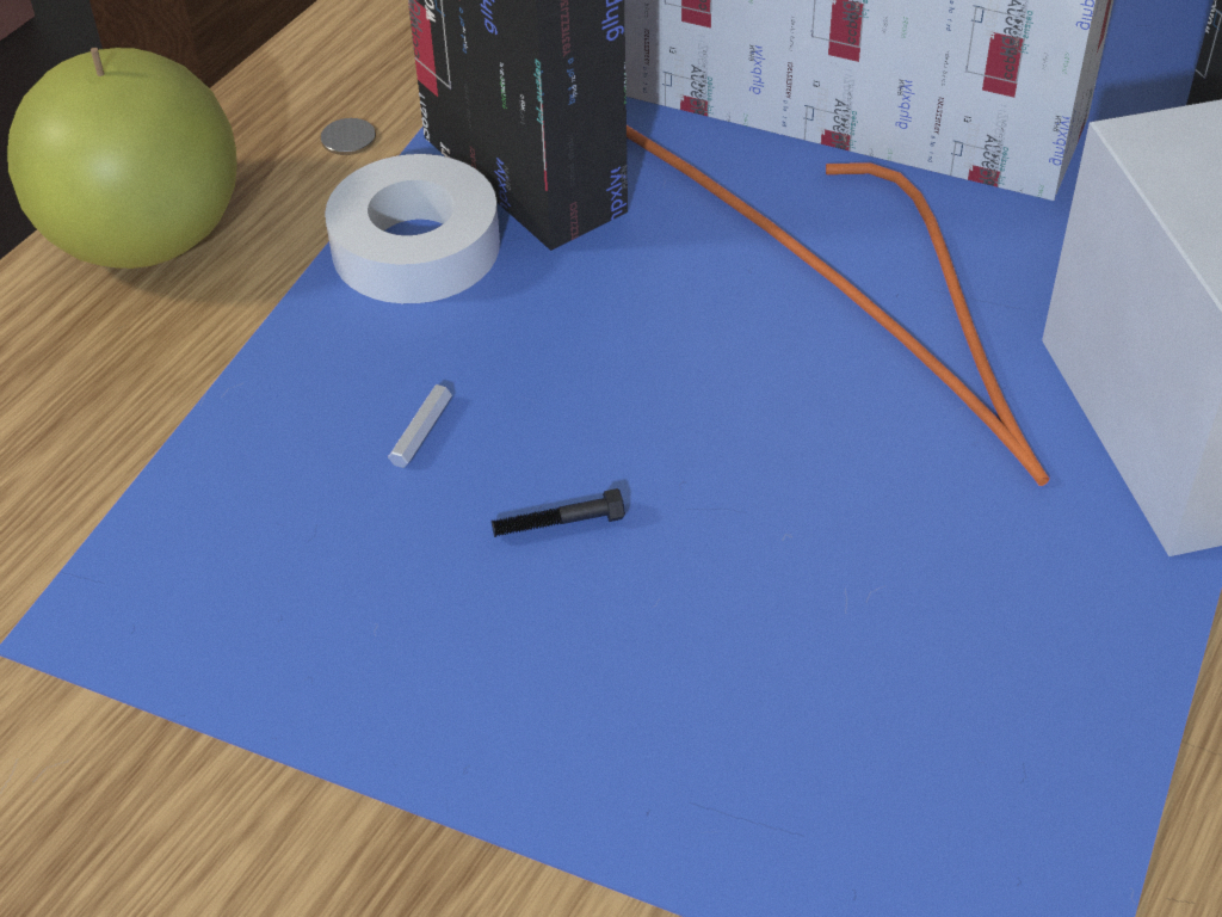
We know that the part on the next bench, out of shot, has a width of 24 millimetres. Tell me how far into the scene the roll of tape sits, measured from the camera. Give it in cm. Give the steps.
True span: about 6.1 cm
Endpoints: (329, 238), (497, 219)
Span in pixels = sqrt((497 - 329)^2 + (238 - 219)^2) = 169 px
Focal length: about 1800 px
Distance = focal length * true span / span in pixels = 1800 * 6.1 / 169 = 65.0 cm
